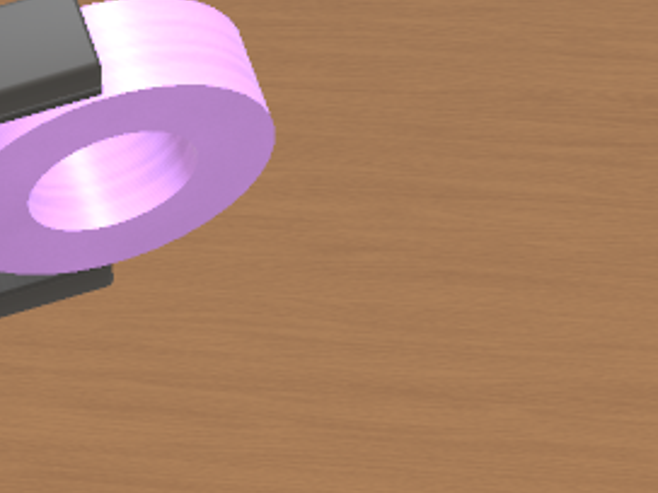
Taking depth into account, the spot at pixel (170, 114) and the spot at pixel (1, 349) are 2.02 m apart.
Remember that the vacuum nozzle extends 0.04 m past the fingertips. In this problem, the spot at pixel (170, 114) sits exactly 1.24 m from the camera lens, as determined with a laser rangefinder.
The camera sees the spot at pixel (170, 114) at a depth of 1.24 m.
